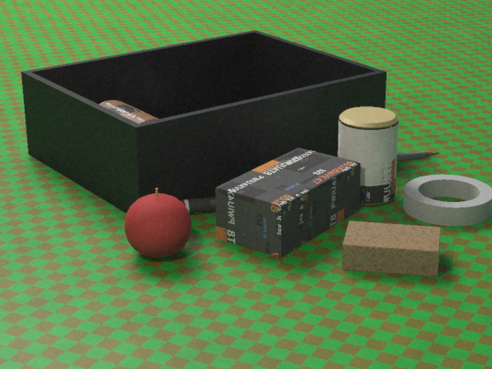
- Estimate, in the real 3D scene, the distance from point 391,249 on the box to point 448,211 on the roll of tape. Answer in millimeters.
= 155
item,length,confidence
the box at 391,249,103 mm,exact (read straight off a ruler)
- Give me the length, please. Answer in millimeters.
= 103
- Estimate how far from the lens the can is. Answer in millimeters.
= 1341
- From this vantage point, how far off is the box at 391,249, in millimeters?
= 1188
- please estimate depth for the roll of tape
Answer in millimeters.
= 1313
